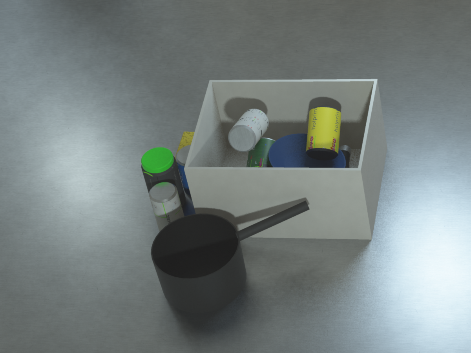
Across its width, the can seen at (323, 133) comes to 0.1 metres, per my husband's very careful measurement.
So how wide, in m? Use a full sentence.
The width across the can seen at (323, 133) works out to 0.1 metres.

